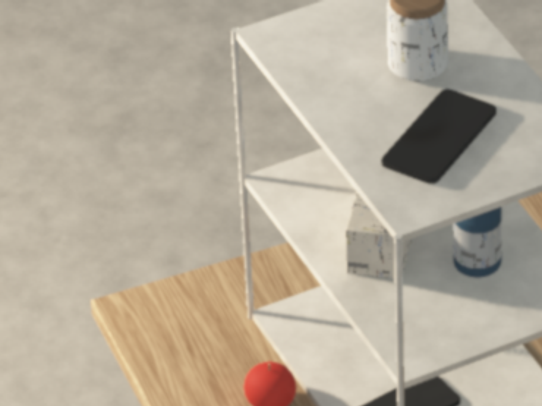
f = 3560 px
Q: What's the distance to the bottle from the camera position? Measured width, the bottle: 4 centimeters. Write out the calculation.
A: True span ≈ 4.0 cm (from the question)
Opposite edges: (454, 241), (500, 241)
Span in pixels = 500 - 454 = 46 px
Depth = focal length * true span / span in pixels = 3560 * 4.0 / 46 = 309.6 cm
